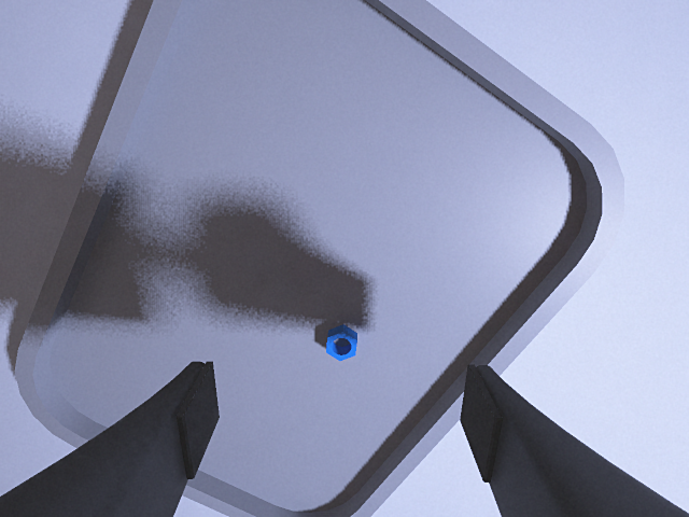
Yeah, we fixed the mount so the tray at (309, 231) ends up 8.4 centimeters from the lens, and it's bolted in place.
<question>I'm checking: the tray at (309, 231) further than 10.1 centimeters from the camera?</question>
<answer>Nope</answer>
